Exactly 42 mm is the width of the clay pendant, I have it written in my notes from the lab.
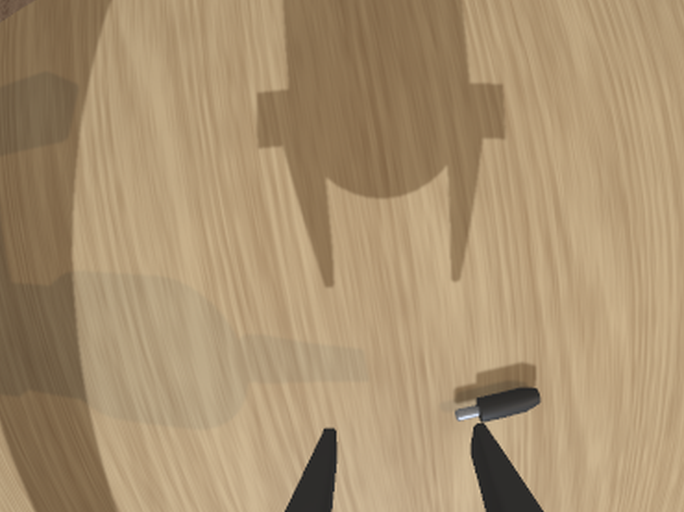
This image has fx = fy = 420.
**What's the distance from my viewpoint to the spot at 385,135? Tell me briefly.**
169 mm or so.

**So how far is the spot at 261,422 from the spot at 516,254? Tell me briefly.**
About 139 mm.

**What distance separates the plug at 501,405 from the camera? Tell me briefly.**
168 mm.

